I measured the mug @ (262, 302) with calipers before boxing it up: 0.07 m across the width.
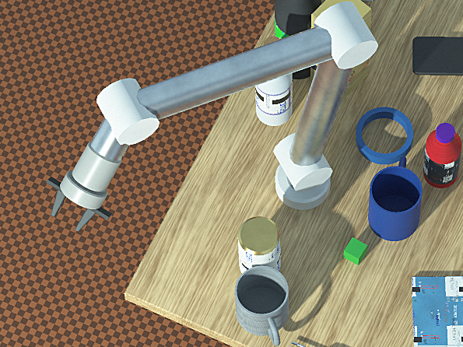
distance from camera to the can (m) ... 3.38
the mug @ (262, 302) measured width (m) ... 0.07
